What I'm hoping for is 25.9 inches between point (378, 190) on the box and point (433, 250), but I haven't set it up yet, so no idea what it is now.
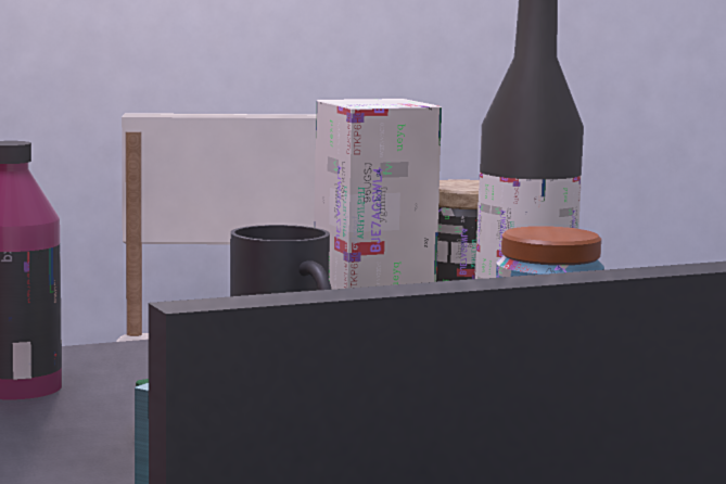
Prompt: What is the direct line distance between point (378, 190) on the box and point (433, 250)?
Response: 2.7 inches or so.

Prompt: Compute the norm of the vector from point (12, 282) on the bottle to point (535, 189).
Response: That's roughly 15.2 inches.

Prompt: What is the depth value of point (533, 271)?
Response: It's about 39.1 inches away.

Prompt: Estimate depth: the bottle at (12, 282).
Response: I'd estimate 43 inches.

